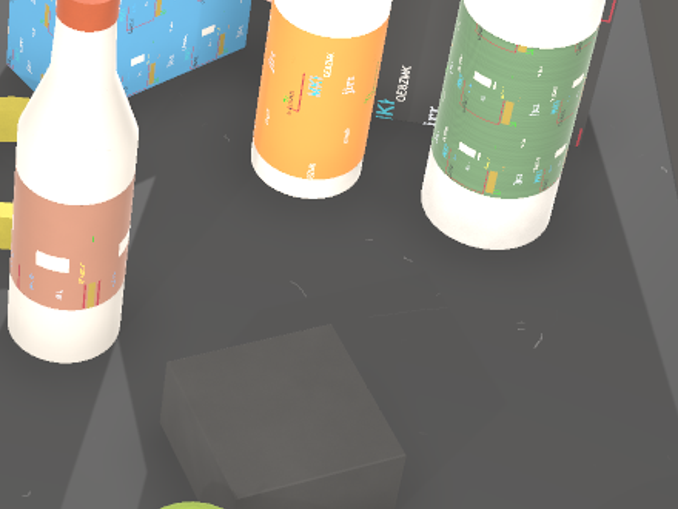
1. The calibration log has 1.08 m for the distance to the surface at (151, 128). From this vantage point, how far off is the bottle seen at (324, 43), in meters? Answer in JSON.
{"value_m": 1}
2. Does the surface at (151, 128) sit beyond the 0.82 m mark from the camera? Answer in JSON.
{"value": true}
